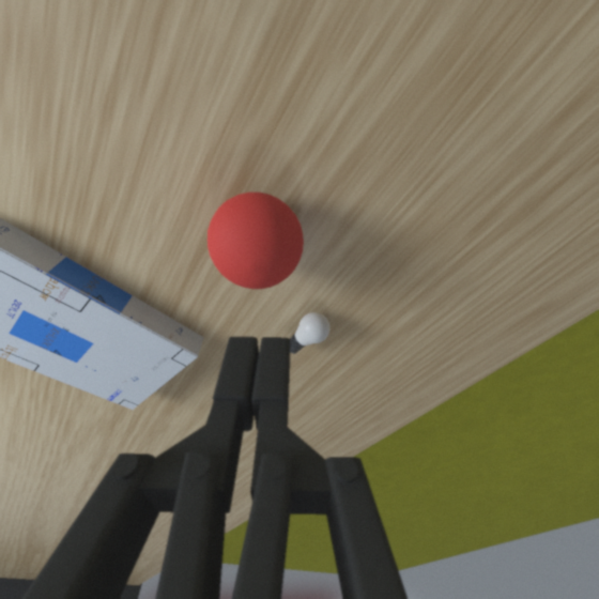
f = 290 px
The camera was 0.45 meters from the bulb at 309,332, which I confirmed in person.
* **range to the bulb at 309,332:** 0.45 meters.
